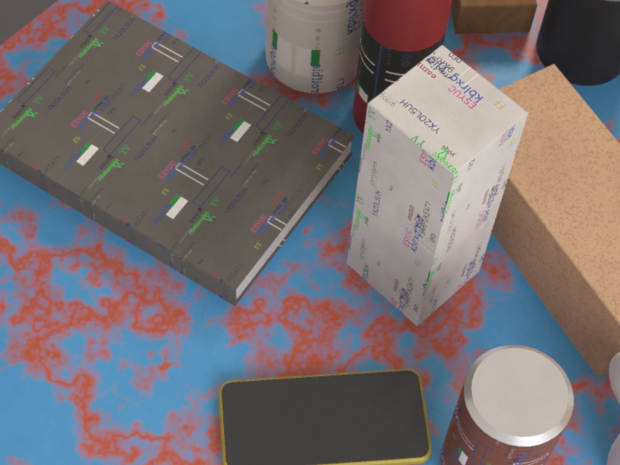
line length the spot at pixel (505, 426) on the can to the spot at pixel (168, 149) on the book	35.2 cm.
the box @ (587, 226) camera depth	90.9 cm.
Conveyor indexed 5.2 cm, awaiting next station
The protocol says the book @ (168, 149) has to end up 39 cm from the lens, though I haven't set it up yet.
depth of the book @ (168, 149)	98.9 cm.
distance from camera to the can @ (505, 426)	78.1 cm.
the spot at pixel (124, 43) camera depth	103.9 cm.
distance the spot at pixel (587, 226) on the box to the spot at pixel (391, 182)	15.6 cm.
